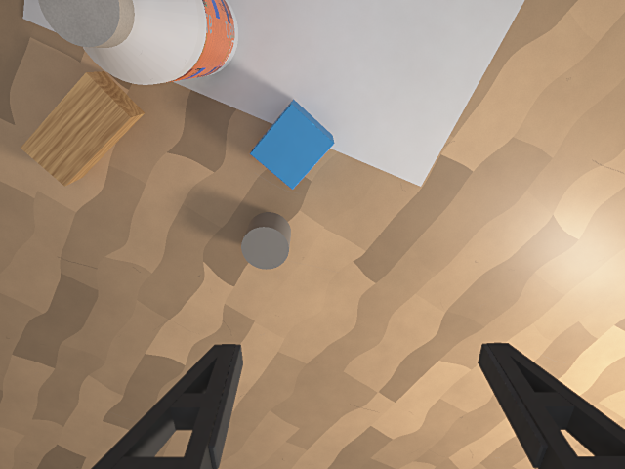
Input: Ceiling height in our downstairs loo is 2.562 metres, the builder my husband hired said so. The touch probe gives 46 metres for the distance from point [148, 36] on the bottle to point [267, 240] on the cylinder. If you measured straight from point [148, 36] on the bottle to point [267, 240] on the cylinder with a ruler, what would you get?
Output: About 0.181 metres, going by the photo. Is 46 metres a typo?
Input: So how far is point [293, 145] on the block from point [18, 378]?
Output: 0.419 metres
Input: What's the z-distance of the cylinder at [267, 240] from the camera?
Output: 0.32 metres
